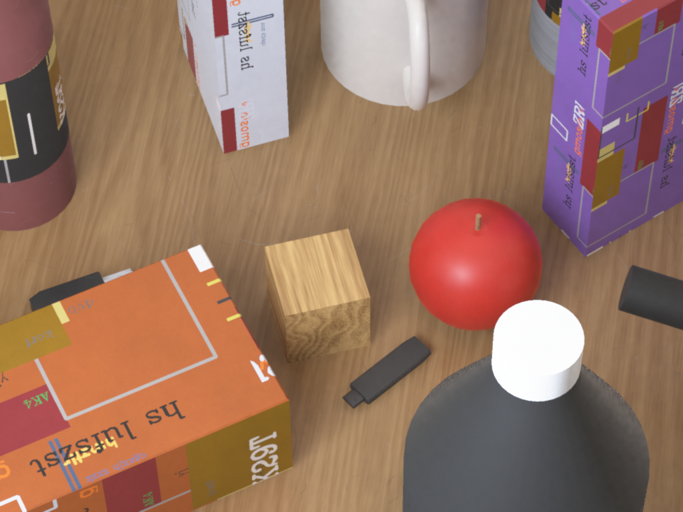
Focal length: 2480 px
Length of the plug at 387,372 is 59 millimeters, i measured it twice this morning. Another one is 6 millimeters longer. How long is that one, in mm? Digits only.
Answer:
65
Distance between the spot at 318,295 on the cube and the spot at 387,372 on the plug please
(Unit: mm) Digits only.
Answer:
64
